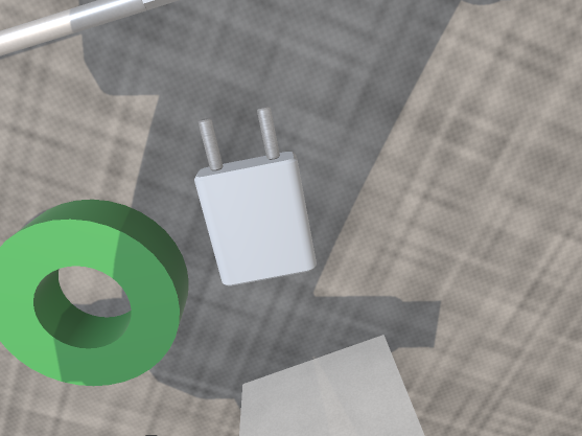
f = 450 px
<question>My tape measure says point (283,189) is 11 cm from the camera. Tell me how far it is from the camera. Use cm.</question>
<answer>11 cm</answer>
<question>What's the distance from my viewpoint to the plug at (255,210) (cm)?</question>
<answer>11 cm</answer>
